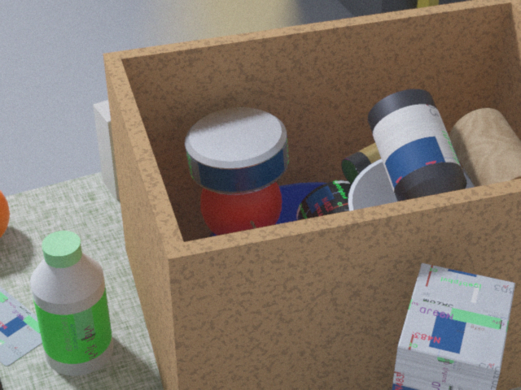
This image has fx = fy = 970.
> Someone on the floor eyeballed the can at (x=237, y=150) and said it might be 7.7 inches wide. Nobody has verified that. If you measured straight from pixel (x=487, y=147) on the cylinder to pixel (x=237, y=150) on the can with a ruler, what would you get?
7.8 inches
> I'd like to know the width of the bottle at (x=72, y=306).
2.2 inches
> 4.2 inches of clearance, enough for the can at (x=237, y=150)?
yes
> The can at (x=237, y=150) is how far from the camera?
30.9 inches
